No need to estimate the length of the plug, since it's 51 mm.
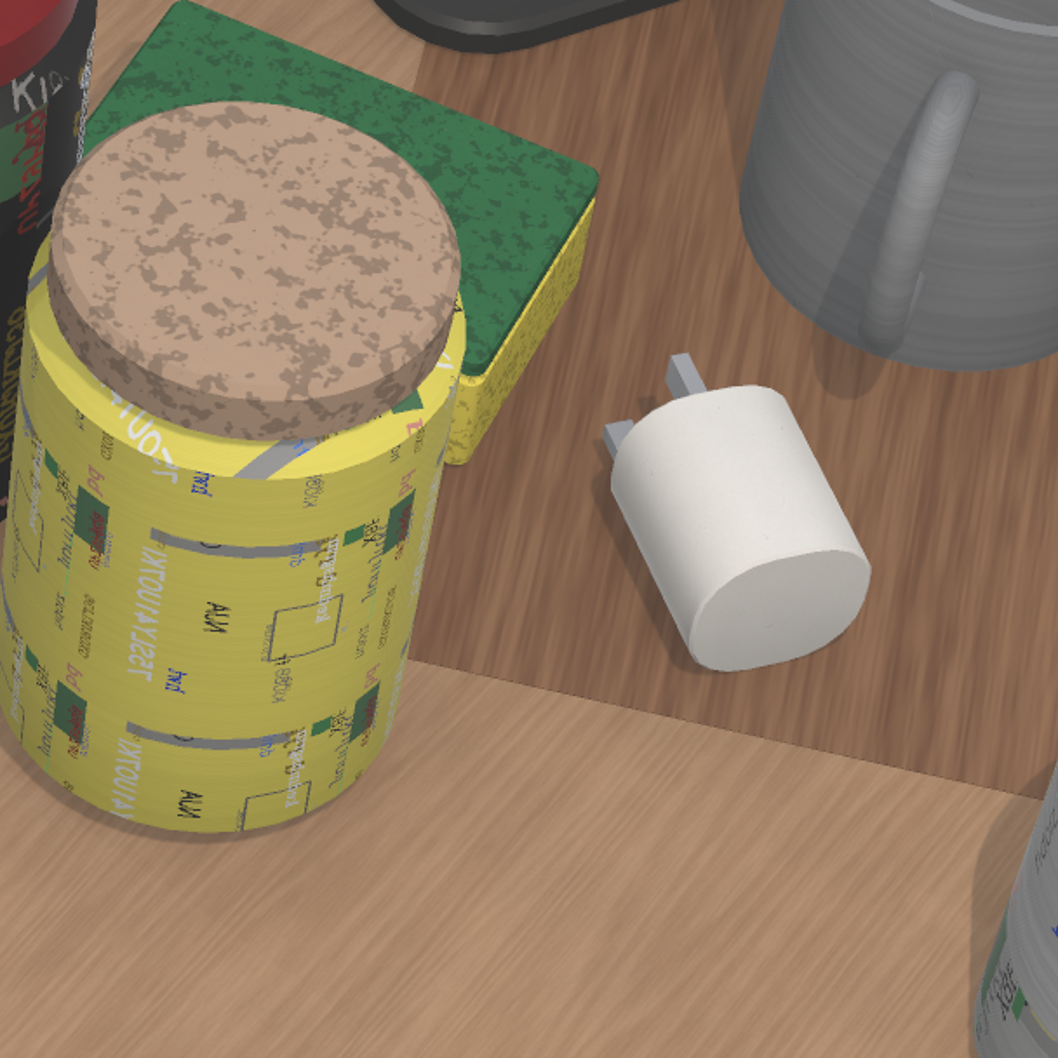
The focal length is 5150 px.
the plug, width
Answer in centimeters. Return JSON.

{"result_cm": 3.1}

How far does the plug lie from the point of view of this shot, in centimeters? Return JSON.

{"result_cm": 79.7}

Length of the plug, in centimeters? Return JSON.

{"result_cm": 5.1}

